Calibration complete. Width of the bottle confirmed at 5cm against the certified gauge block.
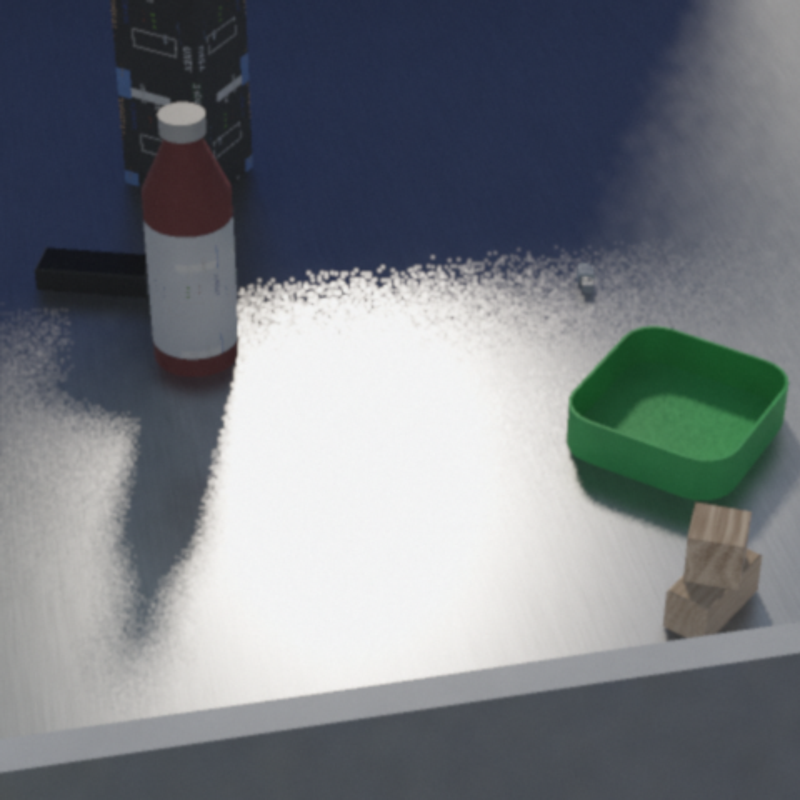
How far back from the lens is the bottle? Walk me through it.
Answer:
Physical span = 5.0 cm, as given
Opposite edges: (145, 242), (233, 237)
Span in the image = √((233 − 145)² + (242 − 237)²) = 88 px
Focal length ≈ 2130 px
Distance from the camera = focal length × physical span / span in the image = 2130 × 5.0 / 88 = 121.0 cm
